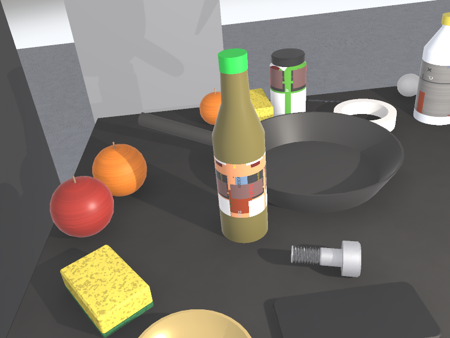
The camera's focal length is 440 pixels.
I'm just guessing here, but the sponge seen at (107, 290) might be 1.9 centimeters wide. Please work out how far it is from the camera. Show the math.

True size ≈ 6.5 cm
Opposite edges: (81, 307), (131, 269)
Size in the image = √((131 − 81)² + (307 − 269)²) = 63 px
Depth = focal length × true size / size in the image = 440 × 6.5 / 63 = 45.4 cm
